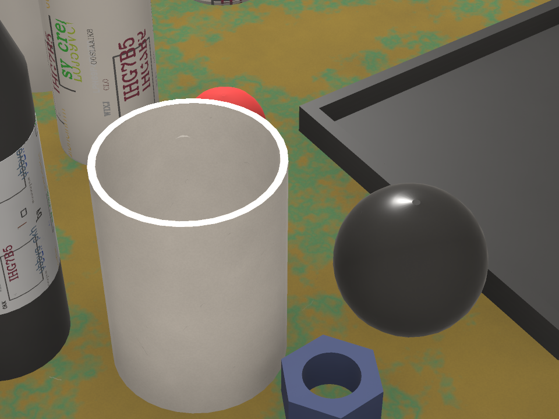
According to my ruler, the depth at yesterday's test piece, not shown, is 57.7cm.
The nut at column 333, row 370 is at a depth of 49.8cm.
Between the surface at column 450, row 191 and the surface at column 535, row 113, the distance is 8.3cm.
